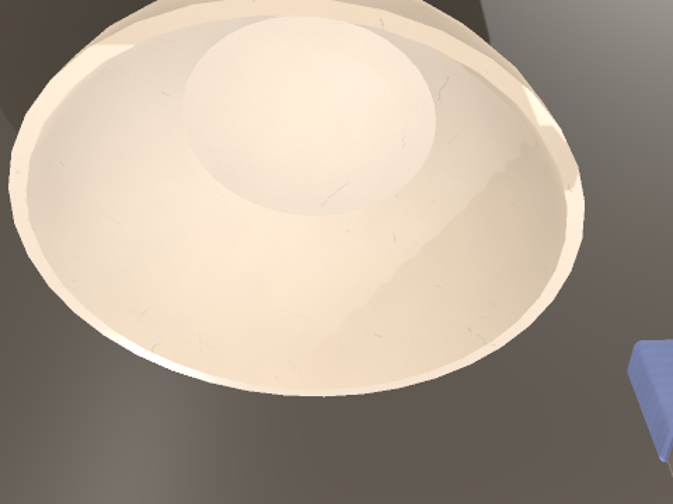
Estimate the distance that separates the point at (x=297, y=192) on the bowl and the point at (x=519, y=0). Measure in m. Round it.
Approximately 0.07 m
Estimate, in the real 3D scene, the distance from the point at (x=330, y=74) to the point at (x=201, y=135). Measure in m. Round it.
Approximately 0.03 m
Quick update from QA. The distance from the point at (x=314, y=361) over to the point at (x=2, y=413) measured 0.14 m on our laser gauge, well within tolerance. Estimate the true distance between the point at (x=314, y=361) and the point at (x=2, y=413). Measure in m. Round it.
0.14 m
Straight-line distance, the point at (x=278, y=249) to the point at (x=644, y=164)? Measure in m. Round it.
Approximately 0.09 m
